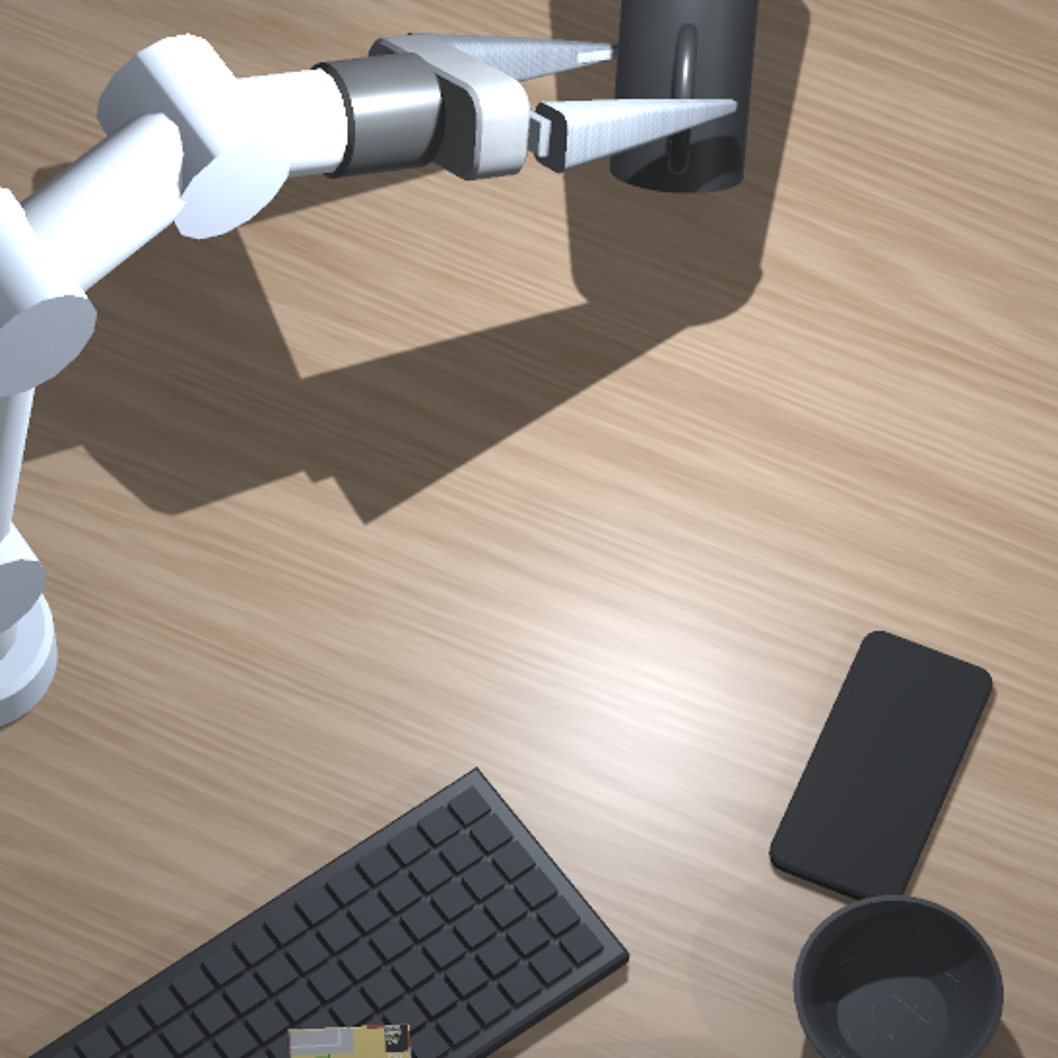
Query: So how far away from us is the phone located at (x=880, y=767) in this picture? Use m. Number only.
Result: 2.27
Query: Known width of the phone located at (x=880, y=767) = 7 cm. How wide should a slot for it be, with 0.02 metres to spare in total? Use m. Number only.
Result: 0.09
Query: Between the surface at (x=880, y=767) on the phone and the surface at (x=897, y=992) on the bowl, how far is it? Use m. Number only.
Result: 0.12
